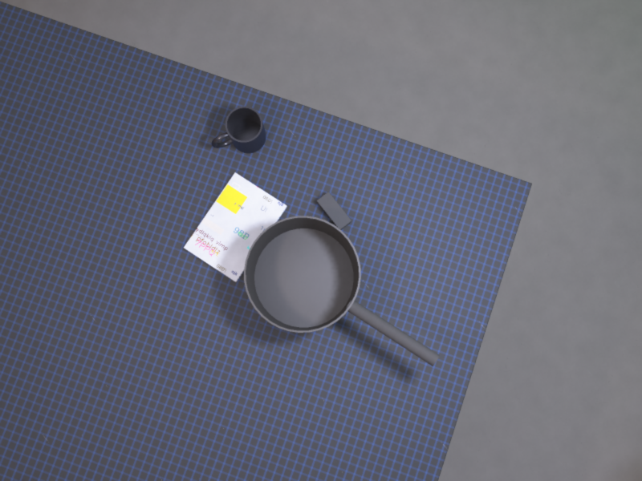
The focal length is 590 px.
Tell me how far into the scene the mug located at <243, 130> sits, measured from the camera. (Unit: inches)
45.6 inches
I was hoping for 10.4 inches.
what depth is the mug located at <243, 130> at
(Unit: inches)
45.6 inches
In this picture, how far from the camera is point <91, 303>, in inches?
44.1 inches
